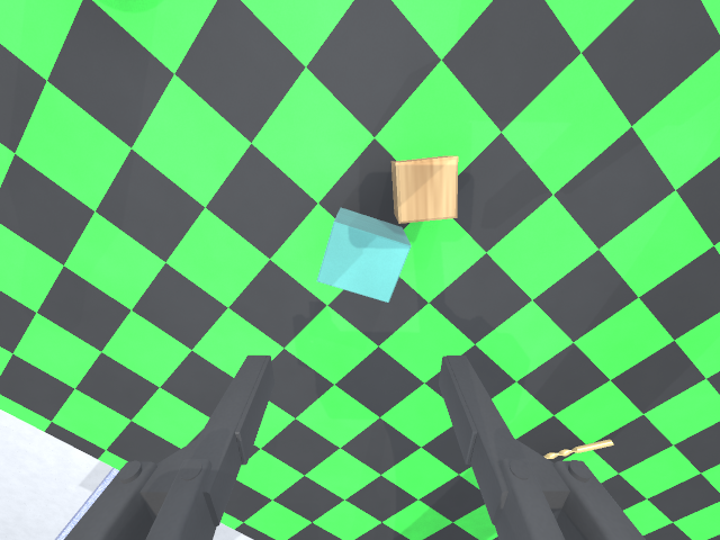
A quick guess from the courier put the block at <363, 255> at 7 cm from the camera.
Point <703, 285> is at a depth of 19 cm.
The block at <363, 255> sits 14 cm from the camera.
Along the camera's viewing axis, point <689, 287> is 19 cm out.
